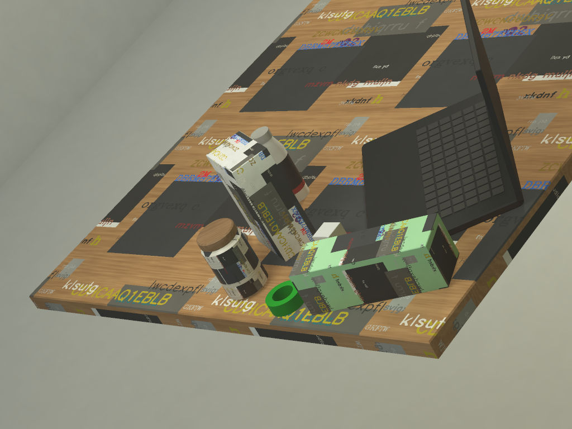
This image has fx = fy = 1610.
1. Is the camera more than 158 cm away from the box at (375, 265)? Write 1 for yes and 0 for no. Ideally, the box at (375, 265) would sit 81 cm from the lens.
1
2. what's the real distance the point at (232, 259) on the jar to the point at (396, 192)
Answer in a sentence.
I get 26 cm.
